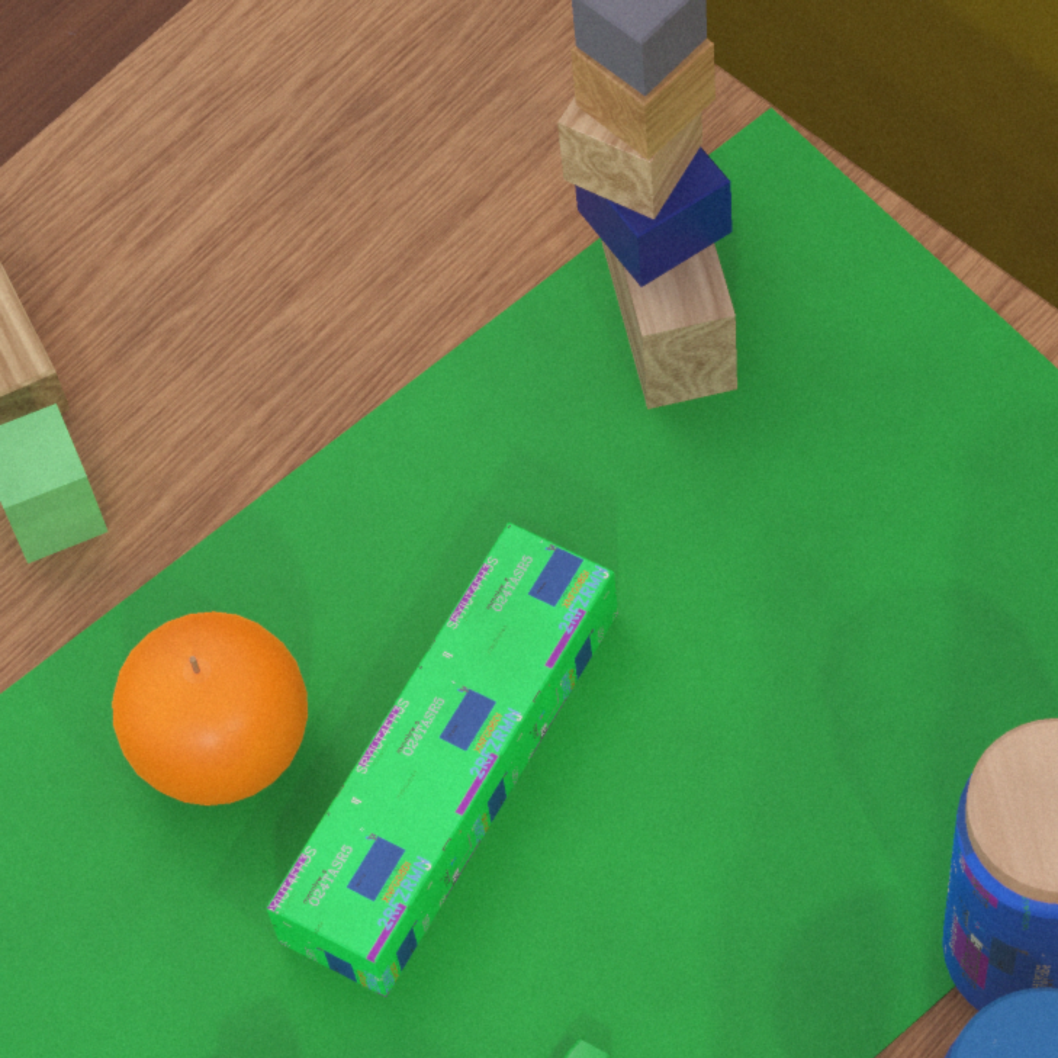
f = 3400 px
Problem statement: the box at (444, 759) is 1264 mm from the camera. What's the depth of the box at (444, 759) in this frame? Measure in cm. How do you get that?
Distance ≈ 126.4 cm, as given
So the depth is 126.4 cm.
